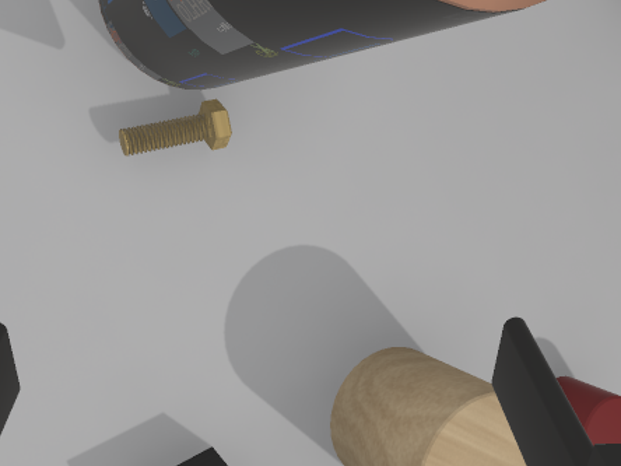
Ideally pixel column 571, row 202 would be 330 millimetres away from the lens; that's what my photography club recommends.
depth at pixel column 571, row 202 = 276 millimetres.
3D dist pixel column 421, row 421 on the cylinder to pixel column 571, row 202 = 125 millimetres.
